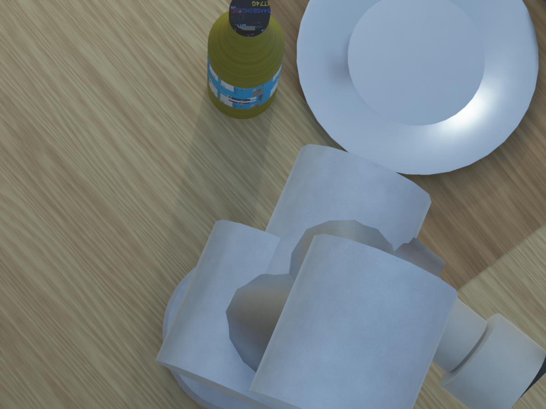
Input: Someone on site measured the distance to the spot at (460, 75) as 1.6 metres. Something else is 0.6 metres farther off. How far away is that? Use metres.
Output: That comes to 2.2 metres.
